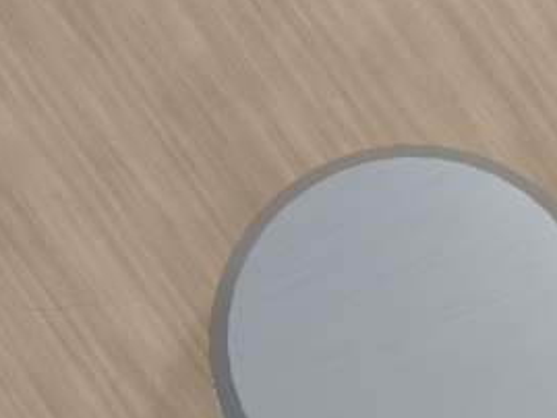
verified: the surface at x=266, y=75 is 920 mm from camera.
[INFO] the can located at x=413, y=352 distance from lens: 861 mm.
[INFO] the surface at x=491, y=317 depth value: 863 mm.
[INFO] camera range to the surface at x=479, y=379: 859 mm.
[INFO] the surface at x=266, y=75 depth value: 920 mm.
